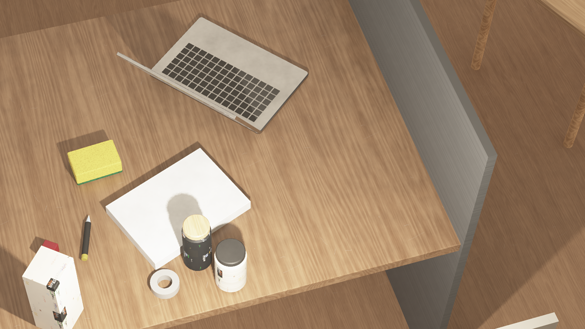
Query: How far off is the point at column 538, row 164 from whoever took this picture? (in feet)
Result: Around 11.9 ft.
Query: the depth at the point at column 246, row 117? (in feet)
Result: Around 9.5 ft.
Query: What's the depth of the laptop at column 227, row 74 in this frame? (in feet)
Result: Around 9.7 ft.
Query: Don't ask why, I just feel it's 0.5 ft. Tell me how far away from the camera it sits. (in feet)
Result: Around 9.7 ft.
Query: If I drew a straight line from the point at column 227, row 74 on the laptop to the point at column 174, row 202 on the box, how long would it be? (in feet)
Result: Around 1.3 ft.
